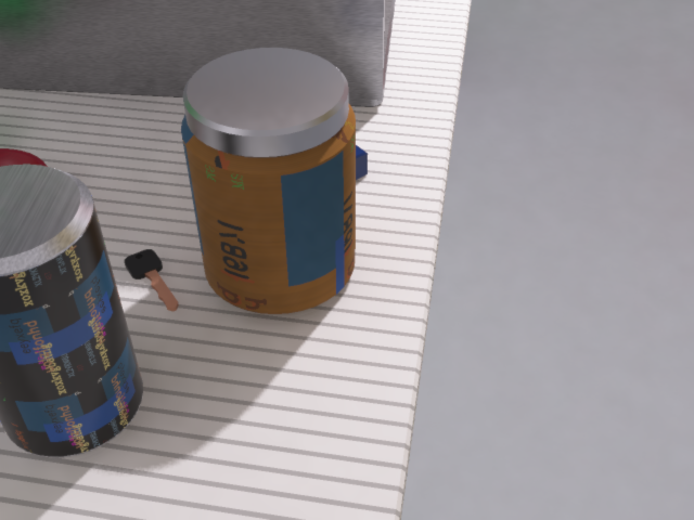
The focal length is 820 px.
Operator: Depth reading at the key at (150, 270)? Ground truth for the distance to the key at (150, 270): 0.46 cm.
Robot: Roughly 0.462m. The 0.46 cm figure must have the wrong number or unit.
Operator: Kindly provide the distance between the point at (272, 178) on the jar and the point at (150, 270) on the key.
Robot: 0.125m
